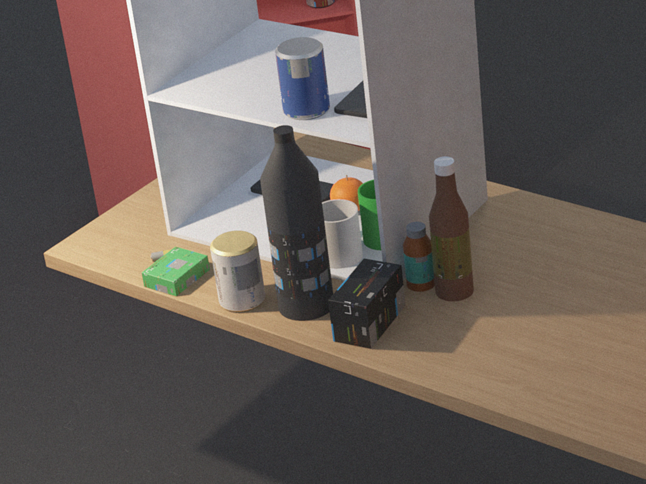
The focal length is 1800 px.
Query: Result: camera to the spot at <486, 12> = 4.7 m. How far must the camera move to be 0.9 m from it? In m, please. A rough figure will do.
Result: 3.8
